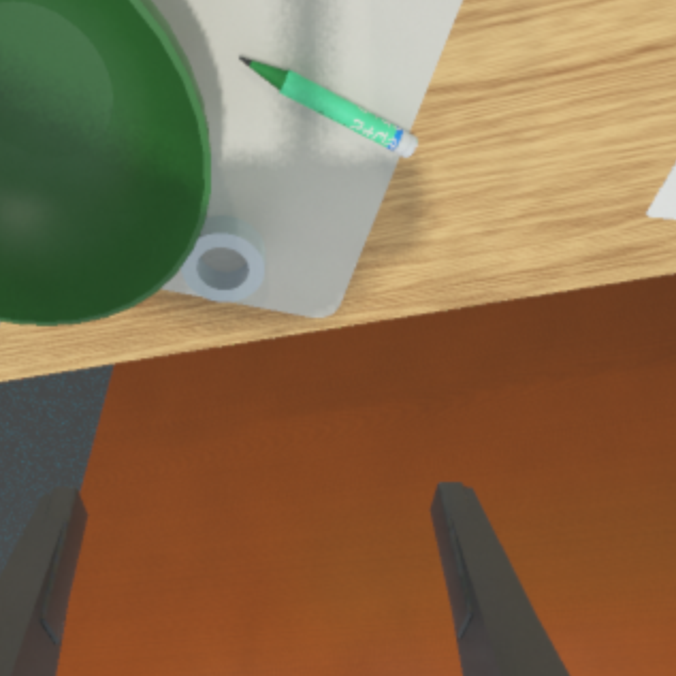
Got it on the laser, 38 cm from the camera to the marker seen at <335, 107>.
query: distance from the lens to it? No need to estimate: it's 38 cm.
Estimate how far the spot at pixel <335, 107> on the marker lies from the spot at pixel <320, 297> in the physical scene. It comes to 15.4 cm.
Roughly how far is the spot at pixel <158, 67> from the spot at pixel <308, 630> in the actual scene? It comes to 60.1 cm.
